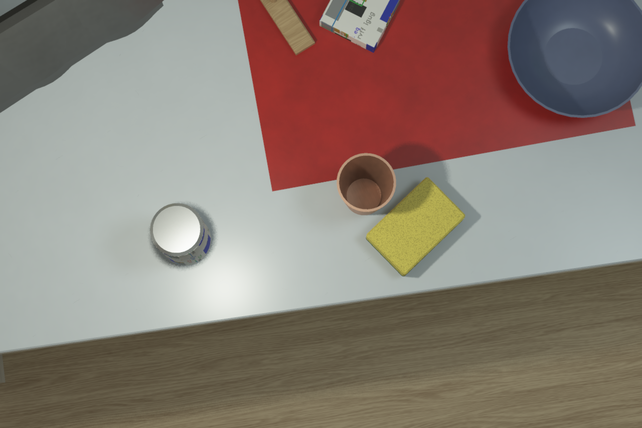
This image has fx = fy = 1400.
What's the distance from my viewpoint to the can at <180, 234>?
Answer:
1.72 meters.
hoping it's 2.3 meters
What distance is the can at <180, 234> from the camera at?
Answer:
1.72 meters.
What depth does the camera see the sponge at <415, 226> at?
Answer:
1.81 meters.
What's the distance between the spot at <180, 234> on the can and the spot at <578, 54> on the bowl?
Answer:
0.59 meters.
